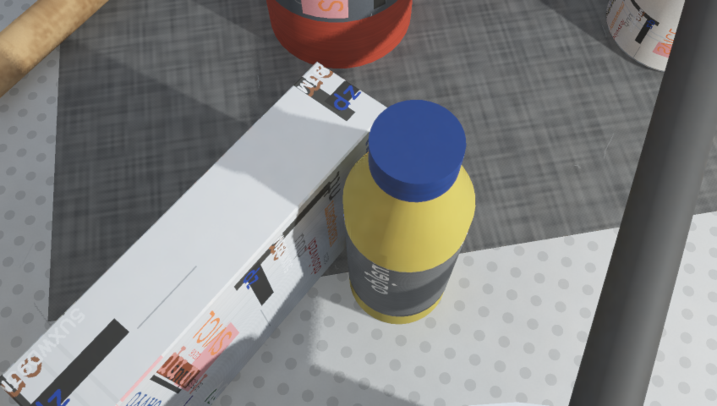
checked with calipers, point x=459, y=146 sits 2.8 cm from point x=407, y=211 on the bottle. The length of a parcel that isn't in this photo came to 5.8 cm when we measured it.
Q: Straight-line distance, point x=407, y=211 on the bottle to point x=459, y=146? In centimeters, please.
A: 2.8 cm.
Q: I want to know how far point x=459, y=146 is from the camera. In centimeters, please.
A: 18.7 cm.
